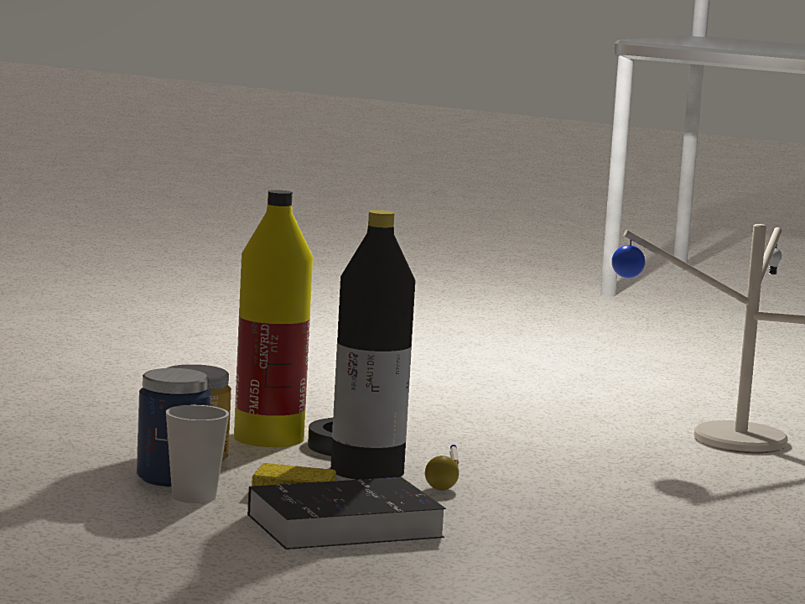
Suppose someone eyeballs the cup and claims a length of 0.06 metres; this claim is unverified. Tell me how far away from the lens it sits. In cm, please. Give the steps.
True size ≈ 11.2 cm
Edges: (197, 405), (197, 502)
Apparent size = 502 - 405 = 97 px
Focal length ≈ 1990 px
Distance from the camera = focal length × true size / apparent size = 1990 × 11.2 / 97 = 229.8 cm
